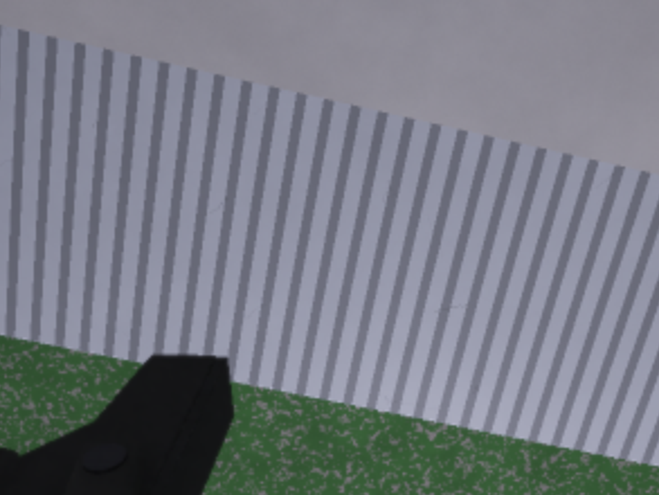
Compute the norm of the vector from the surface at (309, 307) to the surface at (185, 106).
11.1cm
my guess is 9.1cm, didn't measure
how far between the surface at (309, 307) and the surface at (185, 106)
11.1cm
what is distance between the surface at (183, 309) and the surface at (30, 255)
7.5cm
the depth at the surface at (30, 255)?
44.5cm
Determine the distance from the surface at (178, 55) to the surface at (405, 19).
9.9cm
